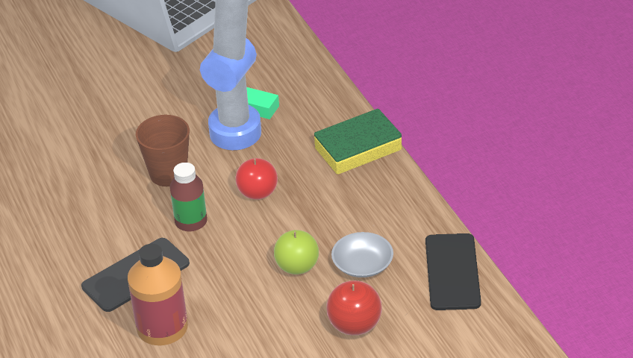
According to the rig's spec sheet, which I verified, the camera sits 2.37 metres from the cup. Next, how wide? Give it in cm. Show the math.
Depth ≈ 237.0 cm (given)
Endpoints: (141, 150), (187, 150)
Apparent span = 187 - 141 = 46 px
Focal length ≈ 1630 px
Physical span = depth × apparent span / focal length = 237.0 × 46 / 1630 = 6.7 cm
